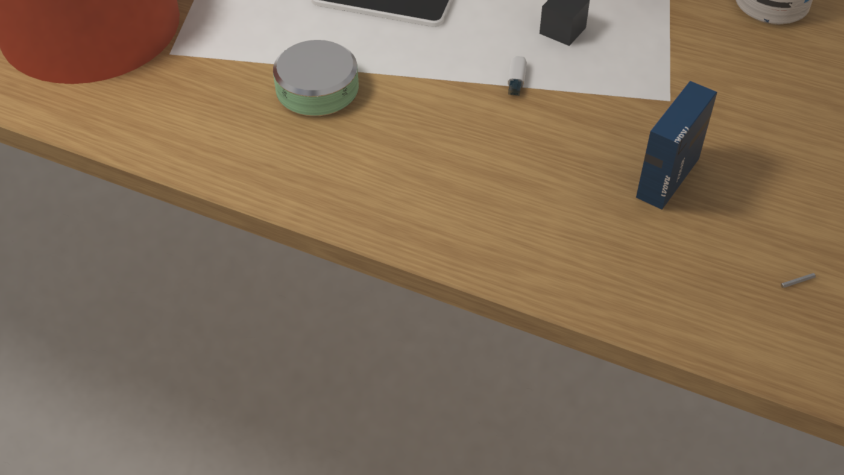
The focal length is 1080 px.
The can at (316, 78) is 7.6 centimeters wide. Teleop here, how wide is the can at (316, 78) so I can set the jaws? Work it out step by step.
Physical size = 7.6 cm (your figure)
No estimate is needed, so the answer is 7.6 cm.
